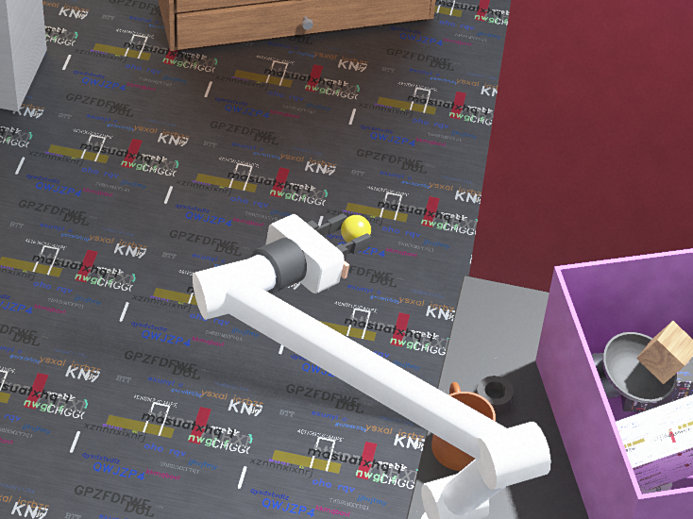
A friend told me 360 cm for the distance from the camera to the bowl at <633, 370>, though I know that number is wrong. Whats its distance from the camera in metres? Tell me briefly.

Its depth is about 2.78 metres.

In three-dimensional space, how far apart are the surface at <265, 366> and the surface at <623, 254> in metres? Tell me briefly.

The distance is about 0.91 metres.

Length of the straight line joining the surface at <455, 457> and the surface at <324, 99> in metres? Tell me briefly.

Around 1.85 metres, point to point.

